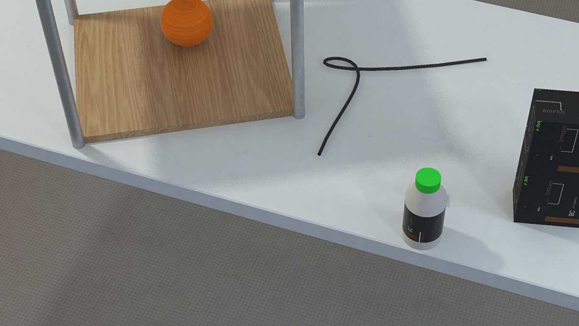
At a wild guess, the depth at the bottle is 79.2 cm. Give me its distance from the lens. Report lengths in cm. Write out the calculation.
Real size ~ 4.8 cm
Opposite edges: (404, 206), (444, 211)
Apparent size = sqrt((444 - 404)**2 + (211 - 206)**2) = 40 px
Focal length ~ 1000 px
Distance = focal length * real size / apparent size = 1000 * 4.8 / 40 = 120.0 cm
